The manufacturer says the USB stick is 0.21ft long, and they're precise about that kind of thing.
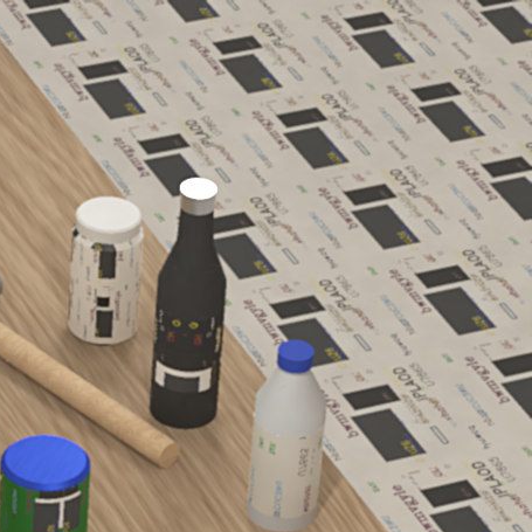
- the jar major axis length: 0.4ft
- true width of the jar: 0.2ft
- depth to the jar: 10.8ft
